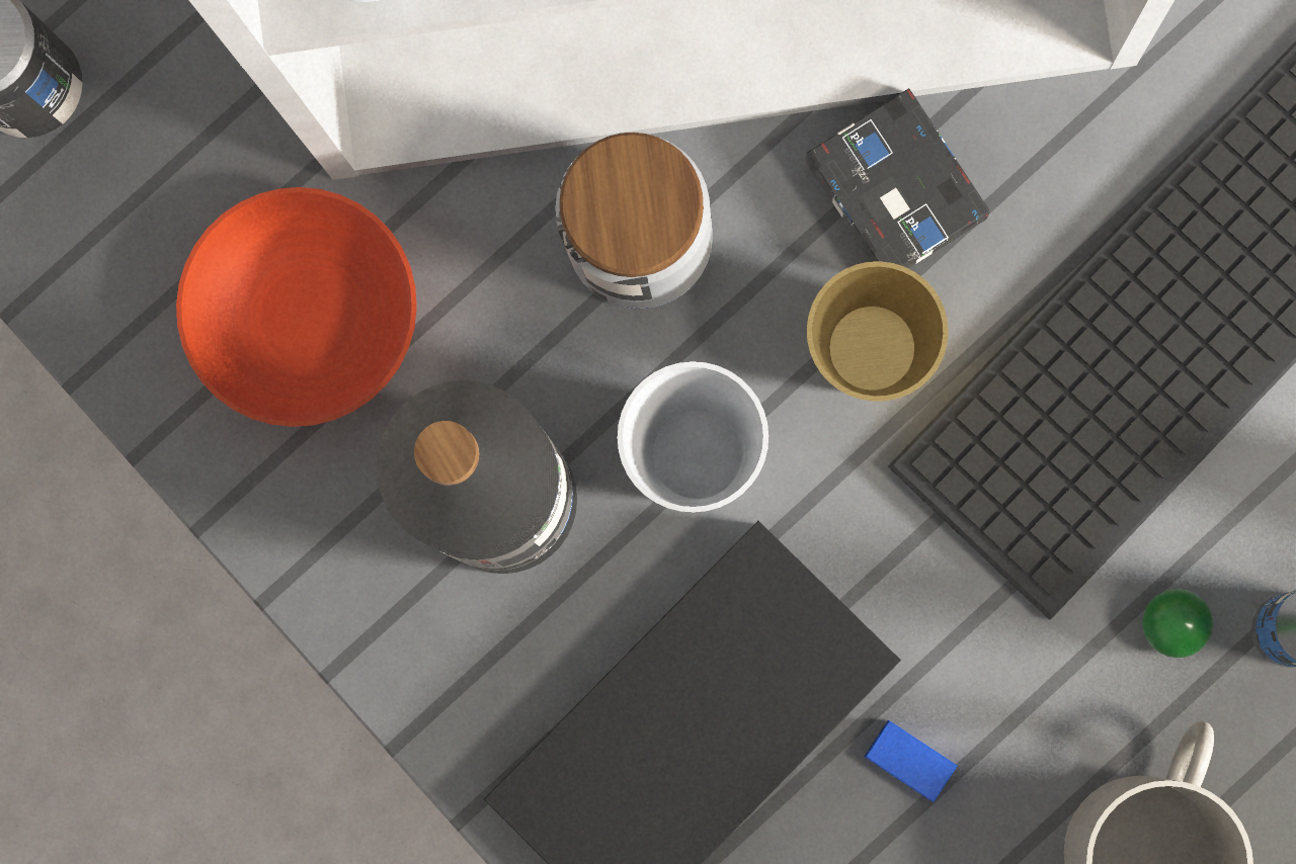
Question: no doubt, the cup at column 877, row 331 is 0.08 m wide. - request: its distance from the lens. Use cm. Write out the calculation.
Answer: Physical size ≈ 8.0 cm, as given
Opposite edges: (807, 337), (947, 325)
Size in pixels = √((947 - 807)² + (337 - 325)²) = 141 px
Focal length ≈ 2800 px
Depth = focal length · physical size / size in pixels = 2800 · 8.0 / 141 = 158.9 cm
